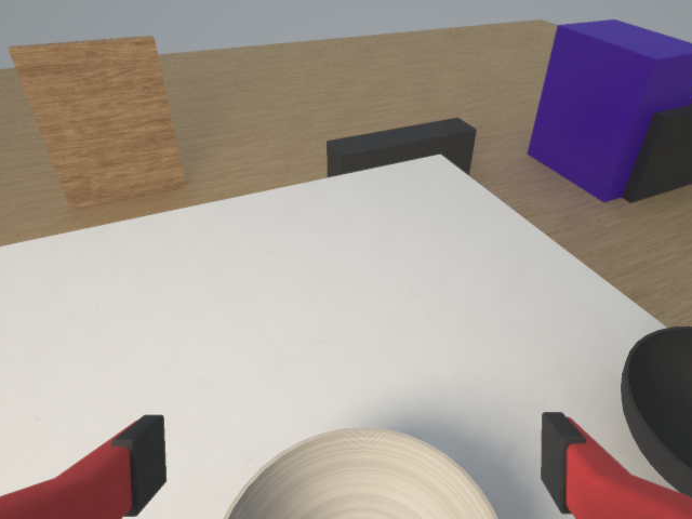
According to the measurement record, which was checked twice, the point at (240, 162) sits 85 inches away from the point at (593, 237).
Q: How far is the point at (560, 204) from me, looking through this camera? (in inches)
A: Approx. 116 inches
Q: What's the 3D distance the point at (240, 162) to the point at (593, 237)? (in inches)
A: 85 inches
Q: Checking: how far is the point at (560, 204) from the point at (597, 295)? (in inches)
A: Approx. 98 inches
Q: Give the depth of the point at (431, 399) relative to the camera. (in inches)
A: Approx. 21 inches
